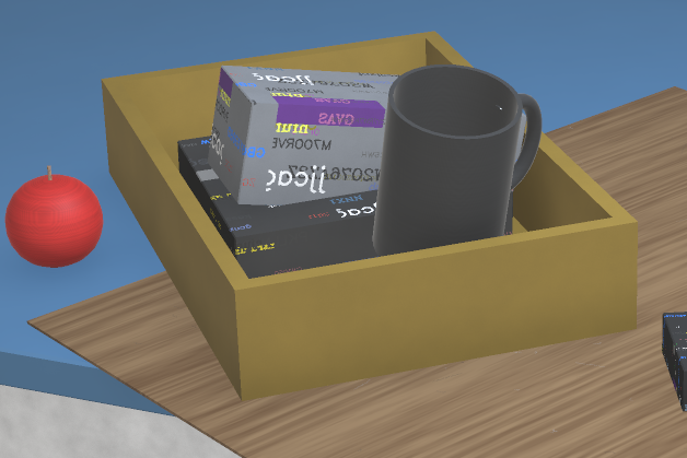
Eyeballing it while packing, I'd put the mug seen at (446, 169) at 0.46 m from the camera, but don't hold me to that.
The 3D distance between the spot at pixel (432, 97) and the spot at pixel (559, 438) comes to 0.24 m.
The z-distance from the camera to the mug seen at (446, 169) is 1.43 m.
